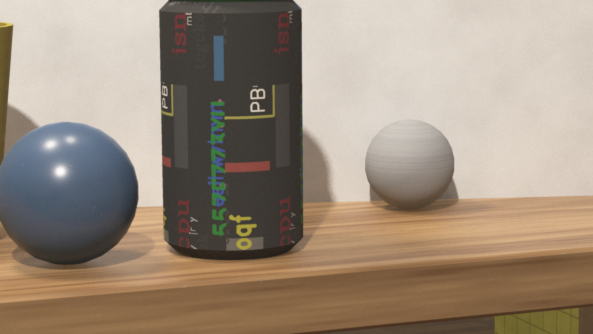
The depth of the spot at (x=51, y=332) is 71 cm.
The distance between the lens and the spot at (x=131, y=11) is 90.4 cm.
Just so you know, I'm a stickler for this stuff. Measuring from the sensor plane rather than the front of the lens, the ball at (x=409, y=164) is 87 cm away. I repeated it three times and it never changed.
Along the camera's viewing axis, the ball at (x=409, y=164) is 87 cm out.
